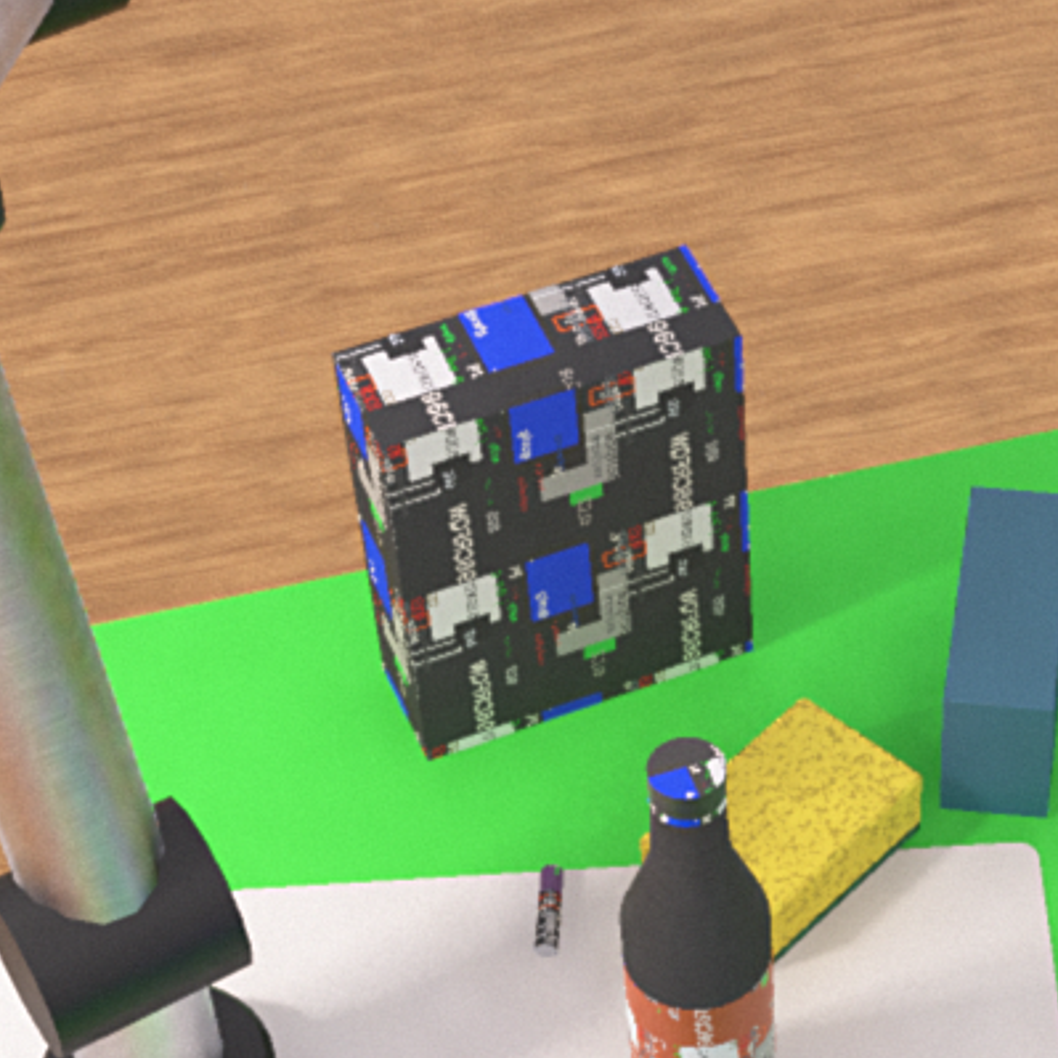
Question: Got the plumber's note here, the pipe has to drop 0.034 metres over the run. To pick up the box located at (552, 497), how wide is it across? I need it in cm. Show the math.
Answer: Distance from the camera ≈ 155.0 cm
Edges: (367, 560), (745, 444)
Size in the image = √((745 − 367)² + (560 − 444)²) = 395 px
Focal length ≈ 3510 px
True size = distance from the camera × size in the image / focal length = 155.0 × 395 / 3510 = 17.4 cm
